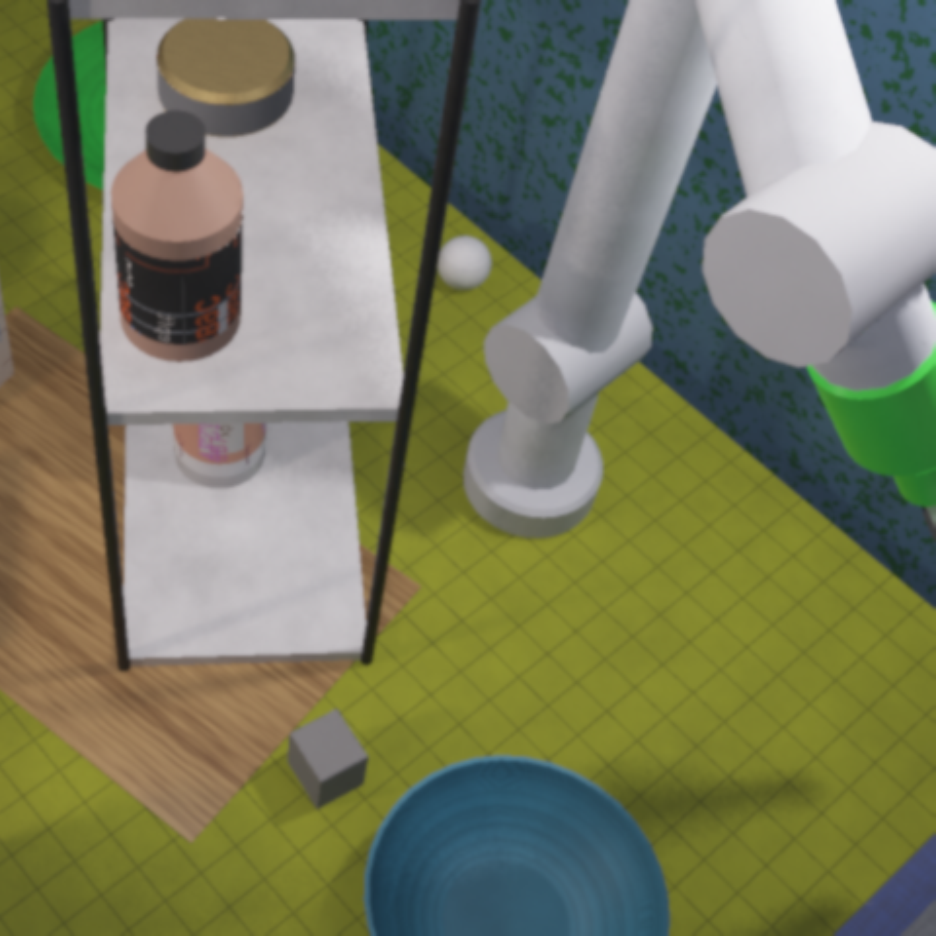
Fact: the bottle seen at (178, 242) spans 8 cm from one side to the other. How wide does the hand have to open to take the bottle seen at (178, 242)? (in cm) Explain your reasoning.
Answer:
True span = 8.0 cm, as given
So the width is 8.0 cm.
